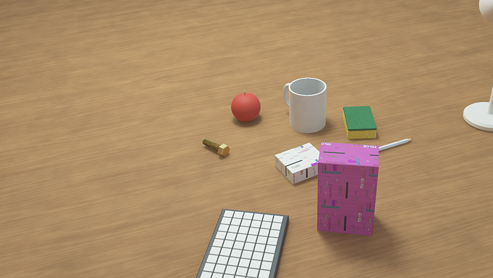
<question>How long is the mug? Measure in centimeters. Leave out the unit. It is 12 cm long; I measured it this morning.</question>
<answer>12</answer>
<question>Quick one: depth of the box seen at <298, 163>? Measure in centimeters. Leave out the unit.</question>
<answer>96.4</answer>
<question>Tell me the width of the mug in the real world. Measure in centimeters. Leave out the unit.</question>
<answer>8.1</answer>
